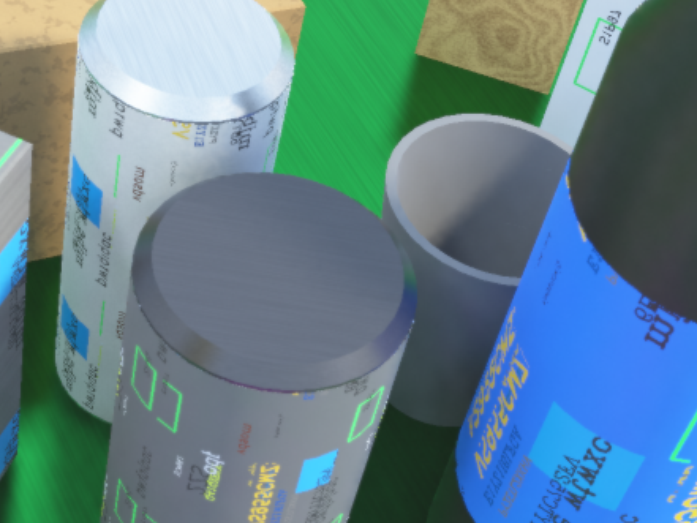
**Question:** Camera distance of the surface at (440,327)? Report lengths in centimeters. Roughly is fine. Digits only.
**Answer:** 45

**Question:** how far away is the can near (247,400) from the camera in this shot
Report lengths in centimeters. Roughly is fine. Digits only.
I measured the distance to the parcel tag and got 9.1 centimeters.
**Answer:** 35

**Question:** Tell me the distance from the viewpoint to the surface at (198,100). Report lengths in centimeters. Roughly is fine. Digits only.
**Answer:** 38

